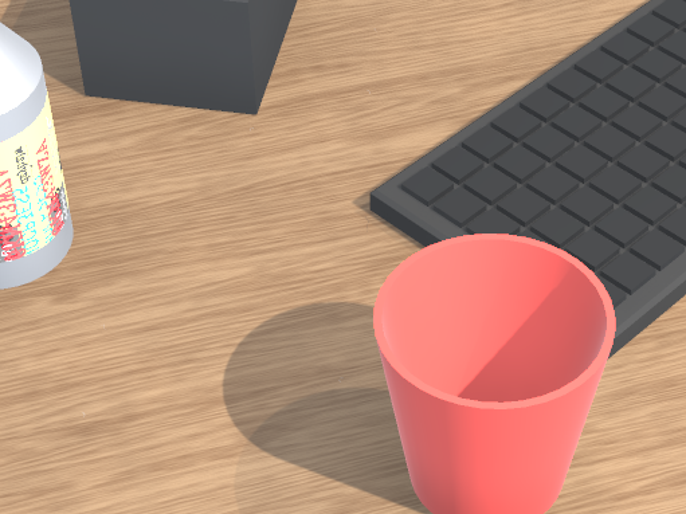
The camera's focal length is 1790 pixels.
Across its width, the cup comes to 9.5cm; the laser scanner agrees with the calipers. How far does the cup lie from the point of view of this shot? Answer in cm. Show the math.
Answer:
Physical size = 9.5 cm (as stated)
Edges: (376, 340), (587, 415)
Apparent size = √((587 − 376)² + (415 − 340)²) = 224 px
Distance = focal length × physical size / apparent size = 1790 × 9.5 / 224 = 75.9 cm
